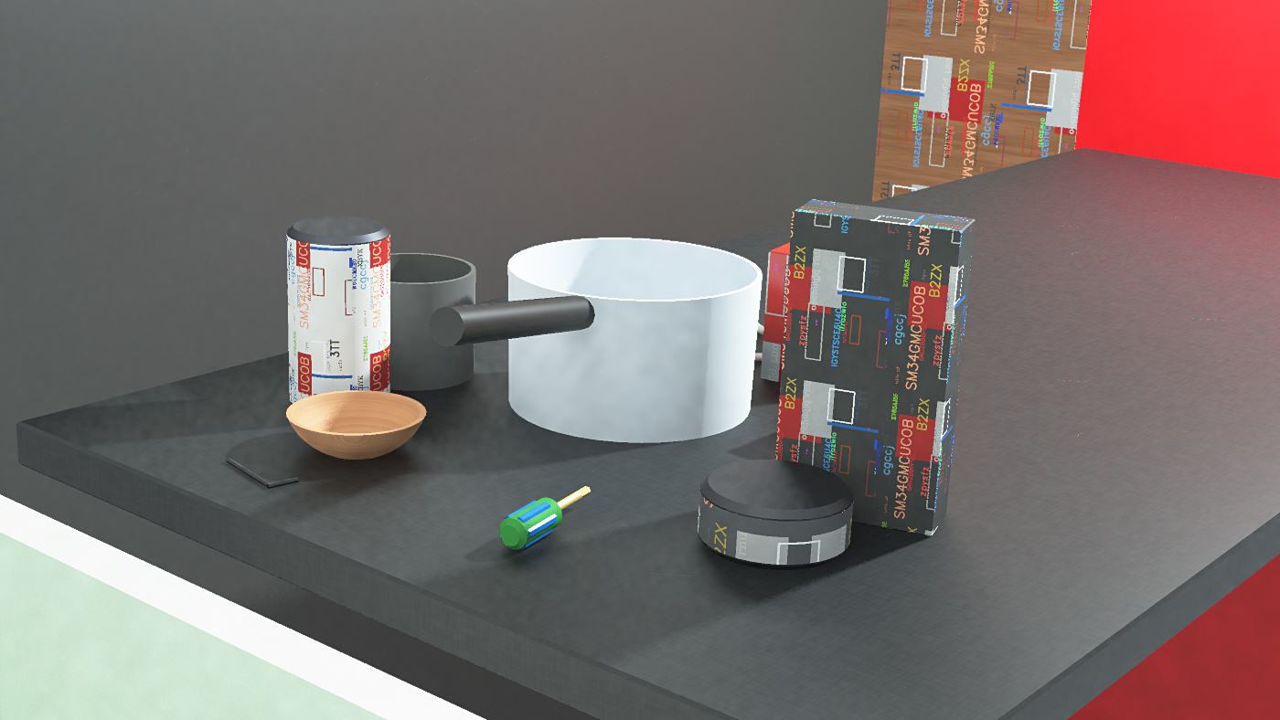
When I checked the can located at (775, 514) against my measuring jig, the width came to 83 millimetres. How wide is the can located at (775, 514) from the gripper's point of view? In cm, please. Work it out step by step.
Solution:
Physical size = 8.3 cm (your figure)
No estimate is needed, so the answer is 8.3 cm.
